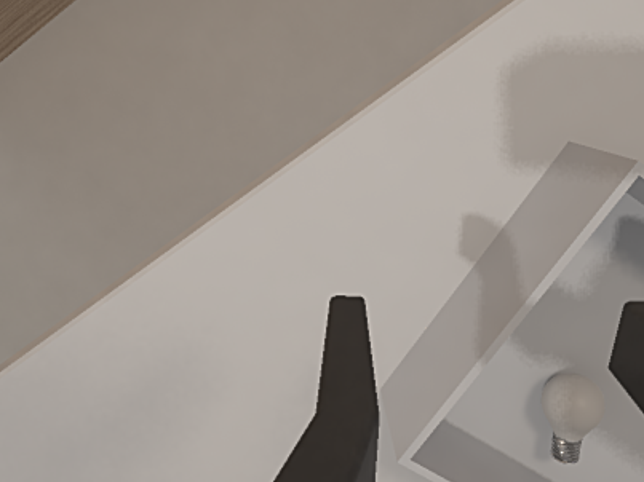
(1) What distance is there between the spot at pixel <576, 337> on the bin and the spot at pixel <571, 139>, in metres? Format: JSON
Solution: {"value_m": 0.086}
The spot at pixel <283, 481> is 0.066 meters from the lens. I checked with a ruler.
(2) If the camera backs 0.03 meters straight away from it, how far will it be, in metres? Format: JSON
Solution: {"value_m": 0.096}
